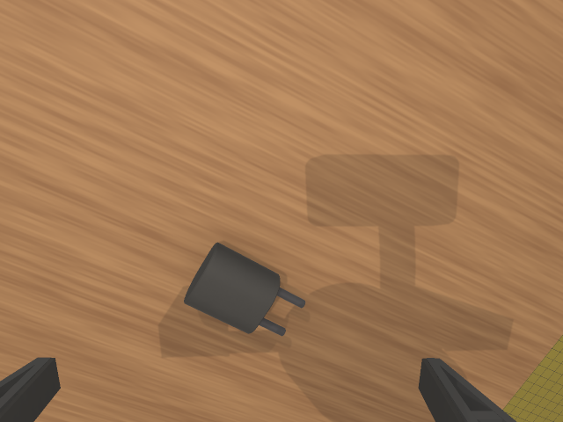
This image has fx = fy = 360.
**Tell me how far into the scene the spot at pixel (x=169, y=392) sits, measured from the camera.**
21 centimeters.

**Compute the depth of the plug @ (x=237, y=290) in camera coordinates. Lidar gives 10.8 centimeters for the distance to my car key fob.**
16.7 centimeters.

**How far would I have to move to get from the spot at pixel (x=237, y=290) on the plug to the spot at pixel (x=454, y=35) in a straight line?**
15.2 centimeters.

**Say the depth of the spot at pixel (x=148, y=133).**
16.7 centimeters.

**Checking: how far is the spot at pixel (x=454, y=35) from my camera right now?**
16.4 centimeters.

